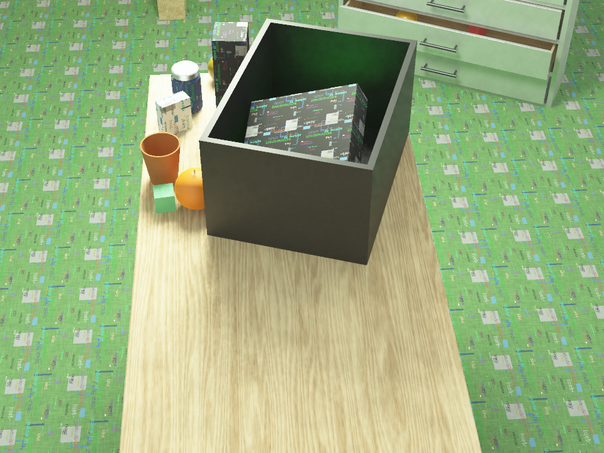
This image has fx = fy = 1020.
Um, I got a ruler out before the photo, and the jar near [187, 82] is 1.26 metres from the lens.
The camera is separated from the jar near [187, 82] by 1.26 metres.
